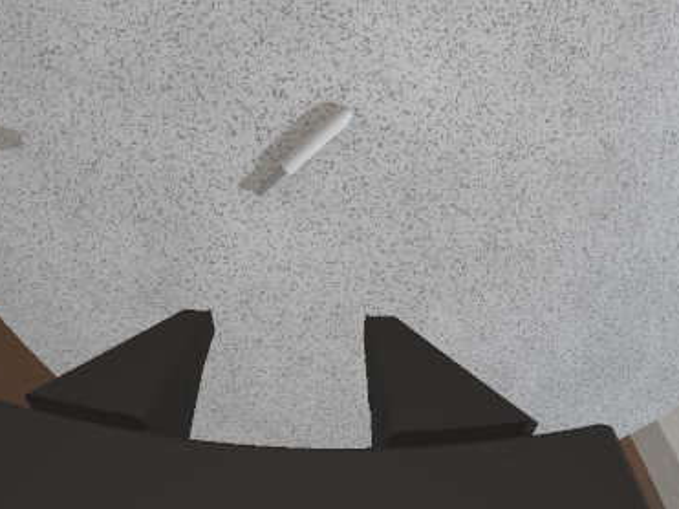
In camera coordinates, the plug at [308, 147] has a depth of 7 in.
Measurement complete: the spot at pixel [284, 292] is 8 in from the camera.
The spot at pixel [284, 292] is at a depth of 8 in.
